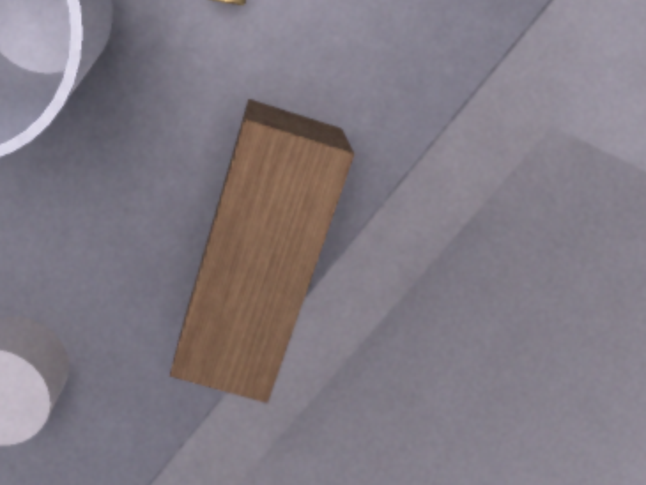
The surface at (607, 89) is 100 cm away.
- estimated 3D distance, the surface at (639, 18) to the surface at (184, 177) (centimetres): 83.8
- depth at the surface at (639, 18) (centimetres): 98
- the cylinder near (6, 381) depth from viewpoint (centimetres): 26.3
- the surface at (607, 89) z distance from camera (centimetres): 100
